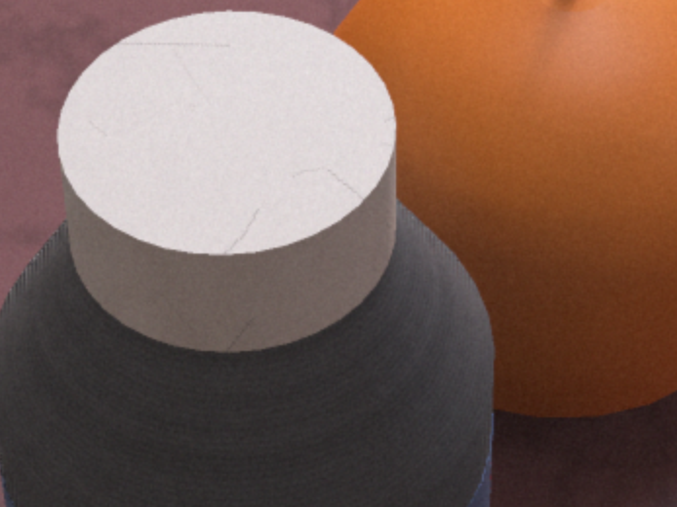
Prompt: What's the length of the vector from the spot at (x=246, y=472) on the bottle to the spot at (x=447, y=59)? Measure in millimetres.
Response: 83 mm

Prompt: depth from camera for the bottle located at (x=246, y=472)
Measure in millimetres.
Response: 270 mm

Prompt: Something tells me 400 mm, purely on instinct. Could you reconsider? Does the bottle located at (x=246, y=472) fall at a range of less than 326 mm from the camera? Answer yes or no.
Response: yes

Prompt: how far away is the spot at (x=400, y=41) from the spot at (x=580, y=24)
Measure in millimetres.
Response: 21 mm

